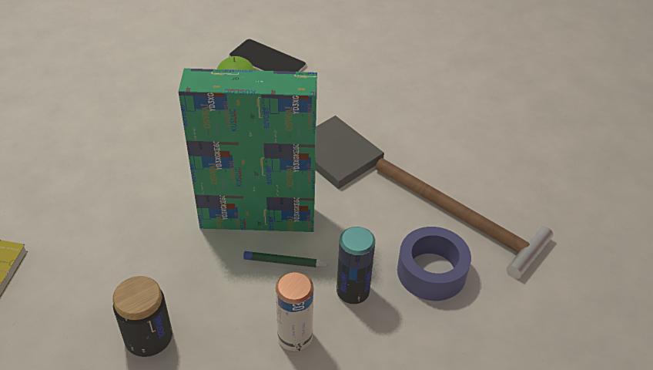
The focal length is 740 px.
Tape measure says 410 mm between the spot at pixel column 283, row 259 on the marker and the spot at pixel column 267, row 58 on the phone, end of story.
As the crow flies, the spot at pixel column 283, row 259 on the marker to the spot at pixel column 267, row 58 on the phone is 410 mm.
